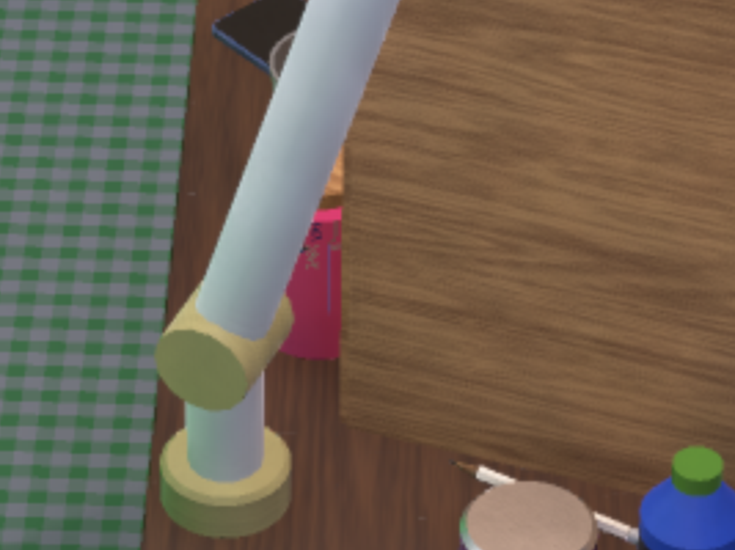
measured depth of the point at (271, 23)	325cm.
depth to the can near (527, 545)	280cm.
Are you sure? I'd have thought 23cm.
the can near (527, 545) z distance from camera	280cm.
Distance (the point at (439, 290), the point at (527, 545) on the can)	17cm.
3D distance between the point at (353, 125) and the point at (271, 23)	48cm.
